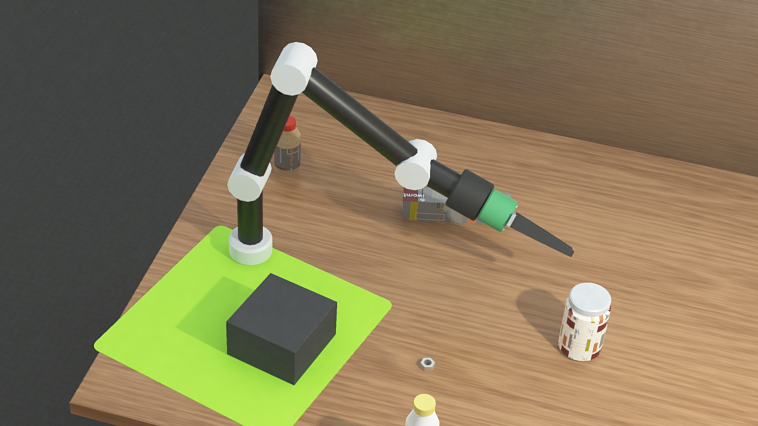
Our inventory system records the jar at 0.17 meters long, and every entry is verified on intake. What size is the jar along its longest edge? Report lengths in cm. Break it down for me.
Real size ≈ 17.0 cm (your figure)
No estimate is needed, so the answer is 17.0 cm.
